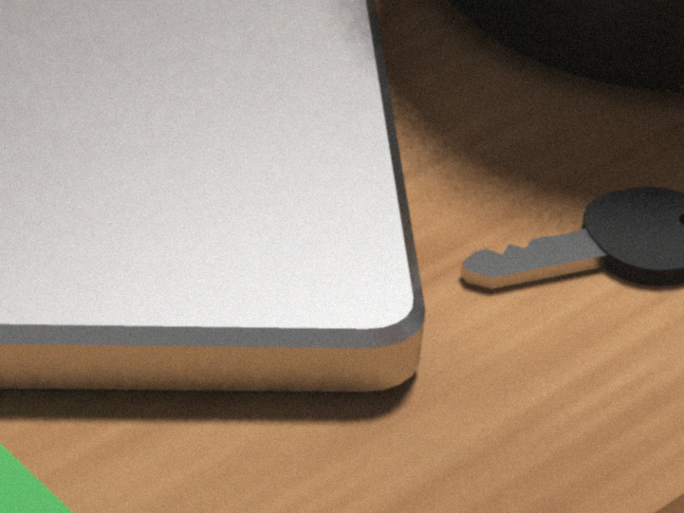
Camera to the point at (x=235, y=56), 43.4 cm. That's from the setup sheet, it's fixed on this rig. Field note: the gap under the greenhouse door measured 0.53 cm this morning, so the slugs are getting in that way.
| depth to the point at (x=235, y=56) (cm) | 43.4 |
